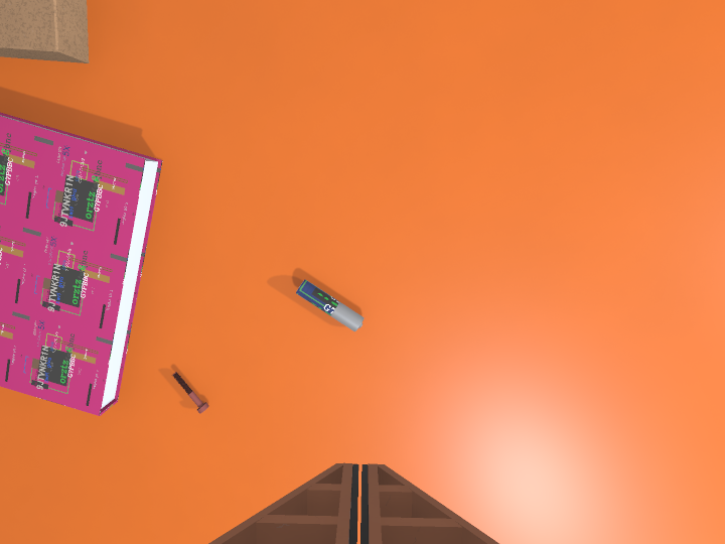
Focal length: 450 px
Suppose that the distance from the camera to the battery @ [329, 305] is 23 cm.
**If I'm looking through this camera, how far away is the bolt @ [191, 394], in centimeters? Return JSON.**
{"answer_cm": 25}

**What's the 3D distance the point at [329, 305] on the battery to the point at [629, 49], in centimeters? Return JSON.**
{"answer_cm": 18.3}

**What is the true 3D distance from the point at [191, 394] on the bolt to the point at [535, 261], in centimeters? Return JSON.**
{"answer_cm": 19.6}

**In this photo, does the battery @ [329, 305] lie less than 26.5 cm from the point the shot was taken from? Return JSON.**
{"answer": true}

